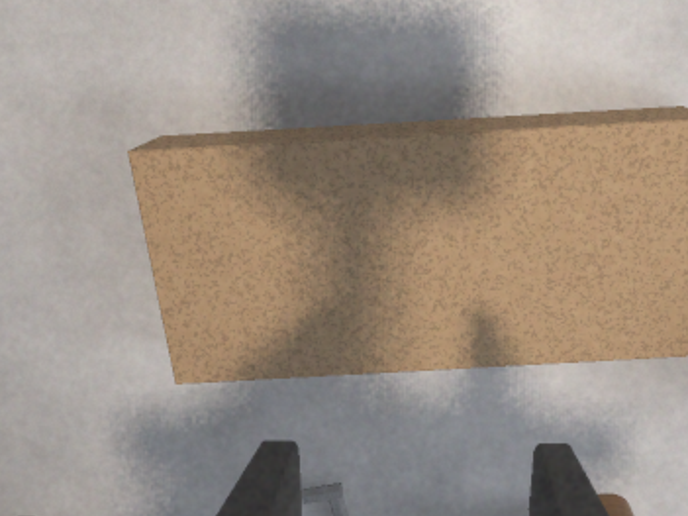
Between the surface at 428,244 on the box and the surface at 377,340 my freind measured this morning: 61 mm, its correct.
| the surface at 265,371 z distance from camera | 394 mm. |
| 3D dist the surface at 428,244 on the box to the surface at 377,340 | 61 mm. |
